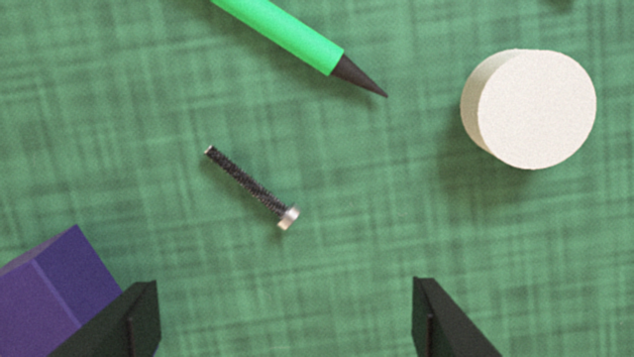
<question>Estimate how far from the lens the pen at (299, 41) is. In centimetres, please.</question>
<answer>about 20.6 centimeters</answer>
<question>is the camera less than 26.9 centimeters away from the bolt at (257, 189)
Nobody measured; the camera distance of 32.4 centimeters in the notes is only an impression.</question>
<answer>yes</answer>
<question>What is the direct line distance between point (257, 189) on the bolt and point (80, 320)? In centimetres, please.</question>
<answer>about 7.6 centimeters</answer>
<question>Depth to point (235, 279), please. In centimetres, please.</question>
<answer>about 23.7 centimeters</answer>
